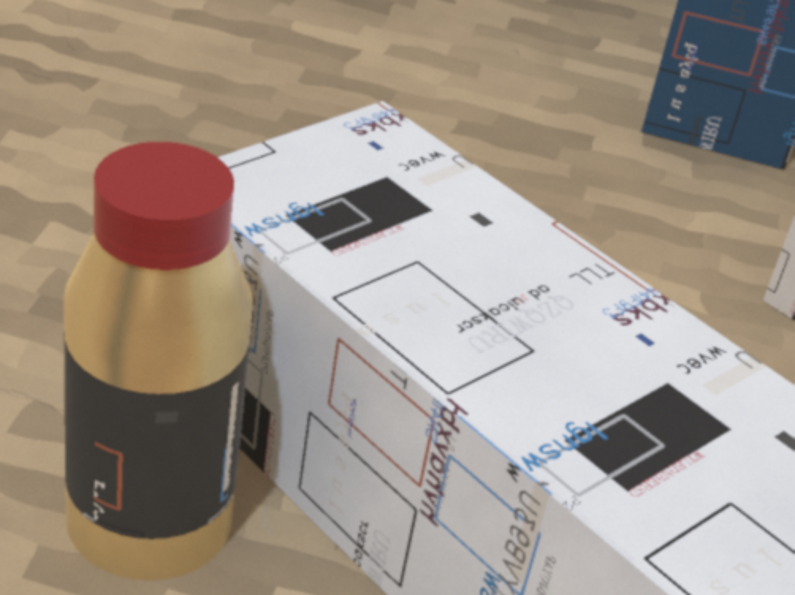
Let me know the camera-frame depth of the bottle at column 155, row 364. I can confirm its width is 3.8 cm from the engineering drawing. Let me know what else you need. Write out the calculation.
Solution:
True size = 3.8 cm (your figure)
Edges: (66, 357), (246, 364)
Apparent size = sqrt((246 - 66)^2 + (364 - 357)^2) = 180 px
Focal length: about 1460 px
Depth = focal length * true size / apparent size = 1460 * 3.8 / 180 = 30.8 cm
